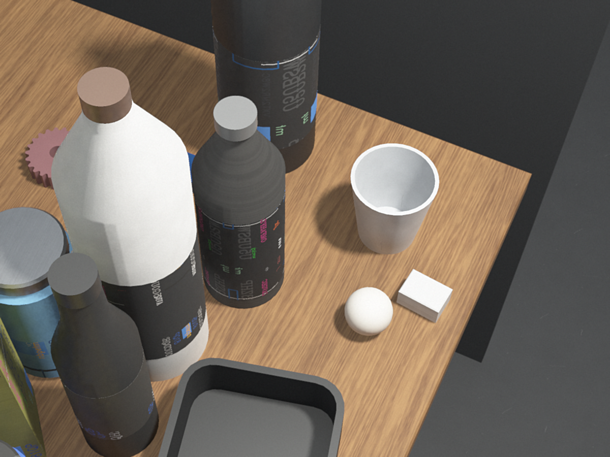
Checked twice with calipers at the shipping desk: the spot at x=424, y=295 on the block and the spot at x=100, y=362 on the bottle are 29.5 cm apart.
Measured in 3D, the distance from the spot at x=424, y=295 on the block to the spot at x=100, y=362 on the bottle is 29.5 cm.
